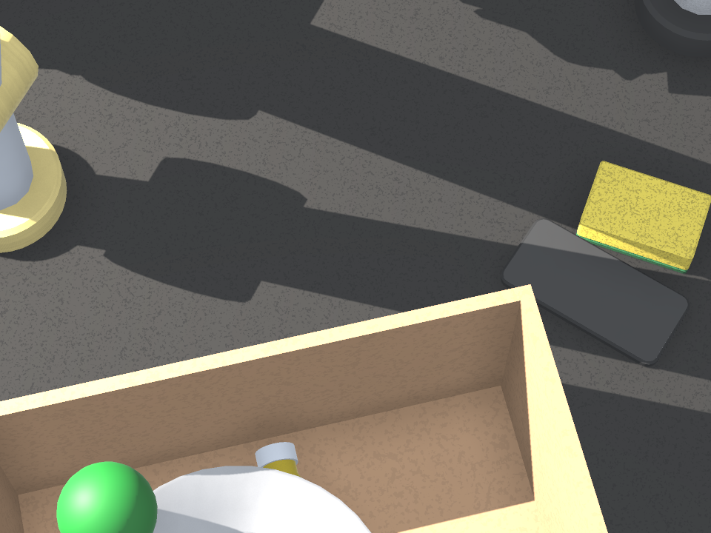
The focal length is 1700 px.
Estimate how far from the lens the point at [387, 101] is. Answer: Roughly 1.432m.
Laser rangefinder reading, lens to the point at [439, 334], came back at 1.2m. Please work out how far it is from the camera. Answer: From what you told me, 1.2m.
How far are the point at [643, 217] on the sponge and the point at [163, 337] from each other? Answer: 0.397m
